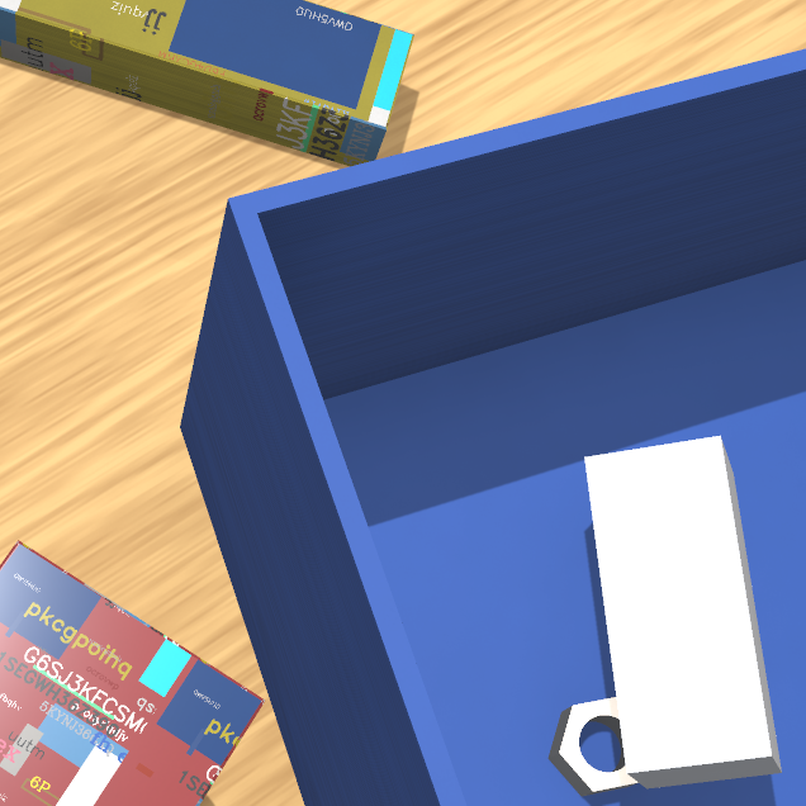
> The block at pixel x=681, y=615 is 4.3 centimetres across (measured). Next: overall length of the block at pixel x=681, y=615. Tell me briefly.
10 centimetres.
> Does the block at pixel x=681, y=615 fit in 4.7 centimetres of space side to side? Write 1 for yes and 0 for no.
1
